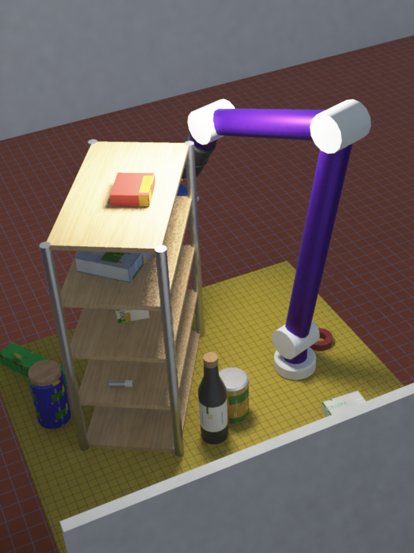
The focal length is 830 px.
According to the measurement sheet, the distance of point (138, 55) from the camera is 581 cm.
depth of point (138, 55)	581 cm.
